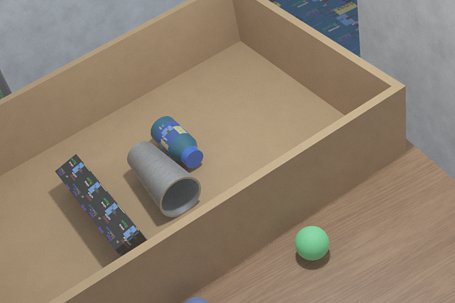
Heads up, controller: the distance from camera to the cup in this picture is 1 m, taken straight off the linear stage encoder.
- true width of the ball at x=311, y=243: 0.042 m.
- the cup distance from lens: 1 m.
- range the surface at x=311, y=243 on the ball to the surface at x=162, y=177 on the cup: 0.226 m.
